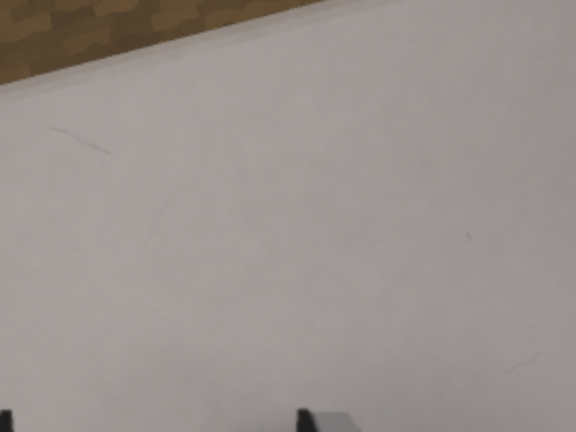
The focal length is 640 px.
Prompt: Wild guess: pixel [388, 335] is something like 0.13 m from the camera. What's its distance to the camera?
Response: 0.177 m

